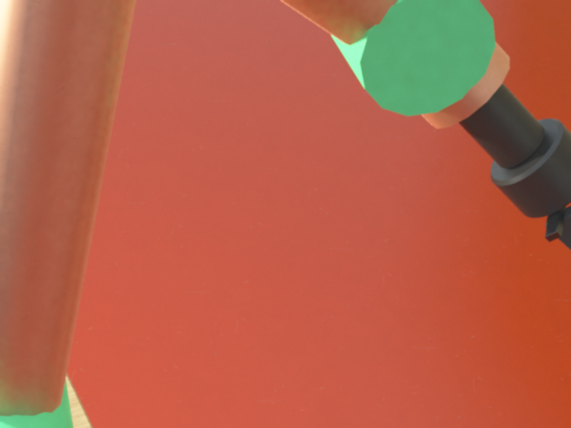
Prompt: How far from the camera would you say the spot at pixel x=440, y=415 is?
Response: 198.2 cm.

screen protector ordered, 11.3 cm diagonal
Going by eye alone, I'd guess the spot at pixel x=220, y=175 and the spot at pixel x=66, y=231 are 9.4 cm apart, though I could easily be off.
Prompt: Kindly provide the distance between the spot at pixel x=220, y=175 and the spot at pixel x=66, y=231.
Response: 190.7 cm.

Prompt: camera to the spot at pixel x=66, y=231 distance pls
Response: 64.2 cm.

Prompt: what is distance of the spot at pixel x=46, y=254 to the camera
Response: 64.6 cm.

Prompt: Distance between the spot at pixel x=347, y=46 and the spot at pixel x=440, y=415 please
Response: 135.7 cm.

